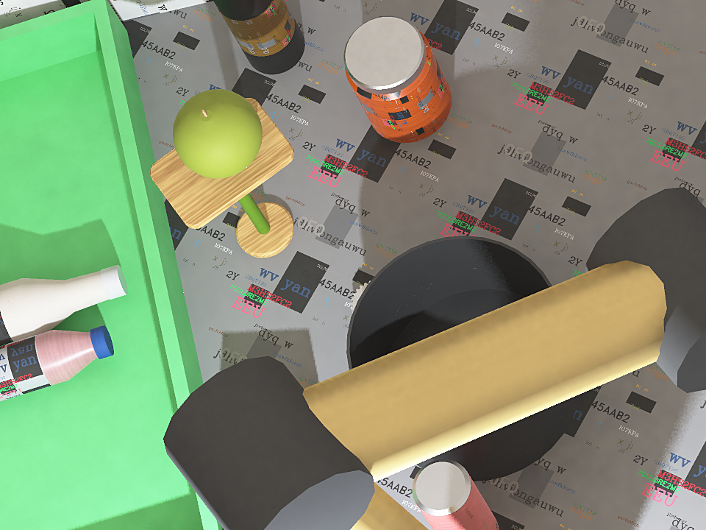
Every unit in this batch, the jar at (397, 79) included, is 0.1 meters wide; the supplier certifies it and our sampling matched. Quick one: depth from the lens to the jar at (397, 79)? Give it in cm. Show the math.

Physical span ≈ 10.0 cm (given)
Edges: (358, 98), (436, 59)
Span in the image = √((436 - 358)² + (98 - 59)²) = 87 px
Focal length ≈ 3260 px
Depth = focal length × physical span / span in the image = 3260 × 10.0 / 87 = 374.7 cm
